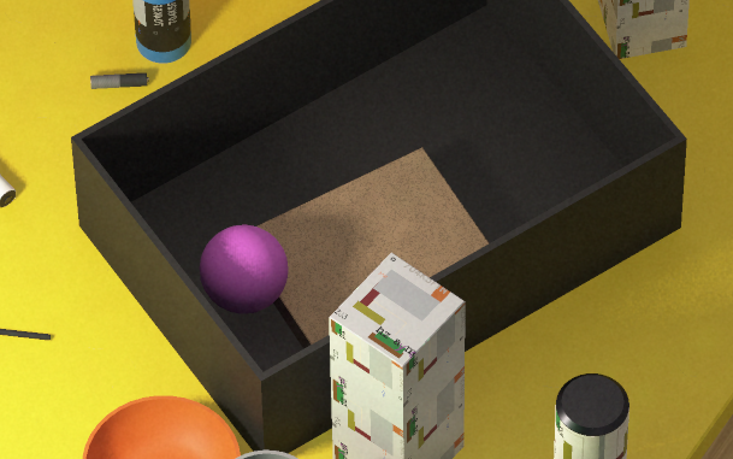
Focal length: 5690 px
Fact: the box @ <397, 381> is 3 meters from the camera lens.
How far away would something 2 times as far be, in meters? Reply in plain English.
That would be 6 meters.
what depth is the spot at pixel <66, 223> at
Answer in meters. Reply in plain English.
Measured from the camera, the spot at pixel <66, 223> is 3.21 meters away.
